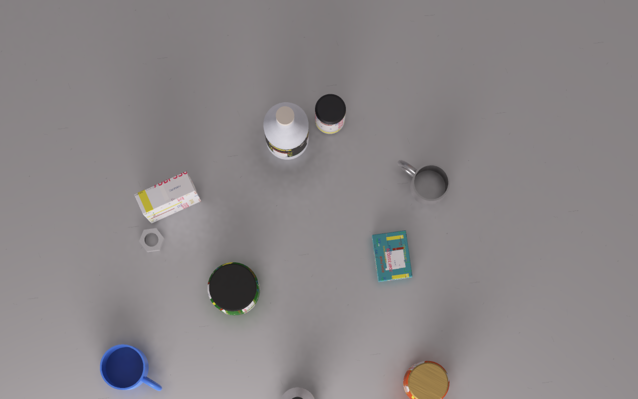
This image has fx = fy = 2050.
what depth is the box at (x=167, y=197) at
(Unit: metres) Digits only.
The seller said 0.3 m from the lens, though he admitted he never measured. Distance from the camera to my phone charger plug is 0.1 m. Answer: 3.4
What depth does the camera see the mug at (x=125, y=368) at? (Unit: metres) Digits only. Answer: 3.6
